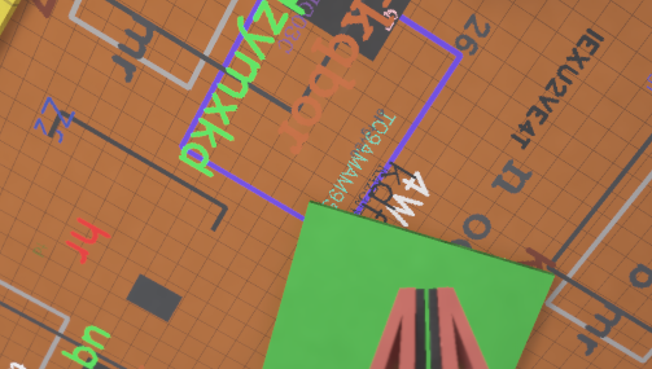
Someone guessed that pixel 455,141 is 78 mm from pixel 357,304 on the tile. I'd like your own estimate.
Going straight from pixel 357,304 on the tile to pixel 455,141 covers 71 mm.
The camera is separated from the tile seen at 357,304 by 197 mm.
